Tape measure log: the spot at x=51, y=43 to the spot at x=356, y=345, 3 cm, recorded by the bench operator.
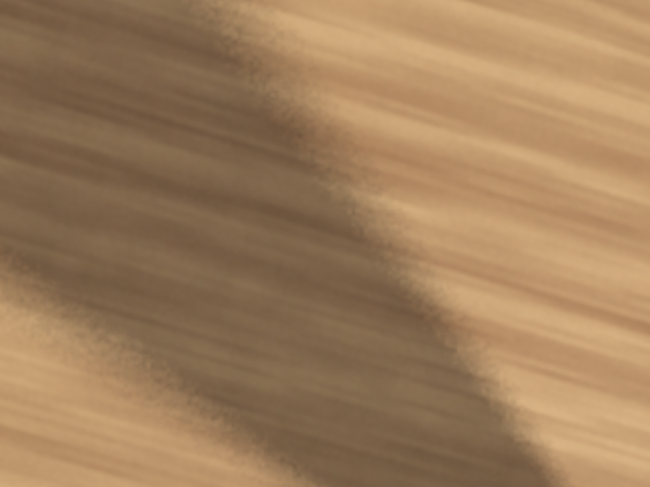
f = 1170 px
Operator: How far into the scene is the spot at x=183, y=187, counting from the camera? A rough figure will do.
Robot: 8 cm
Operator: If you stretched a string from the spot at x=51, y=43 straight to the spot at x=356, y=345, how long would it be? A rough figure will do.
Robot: 3 cm
